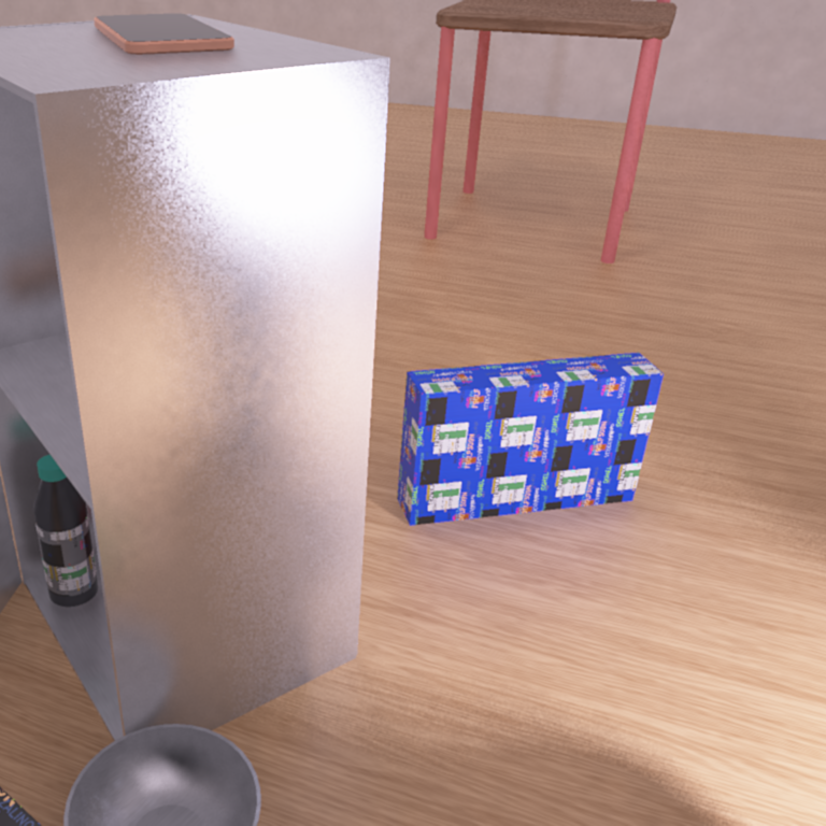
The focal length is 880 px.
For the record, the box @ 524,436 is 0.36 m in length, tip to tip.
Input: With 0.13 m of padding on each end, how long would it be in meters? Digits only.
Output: 0.62
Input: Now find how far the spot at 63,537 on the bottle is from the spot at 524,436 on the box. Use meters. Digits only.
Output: 0.63
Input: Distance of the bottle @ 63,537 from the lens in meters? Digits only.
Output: 1.052
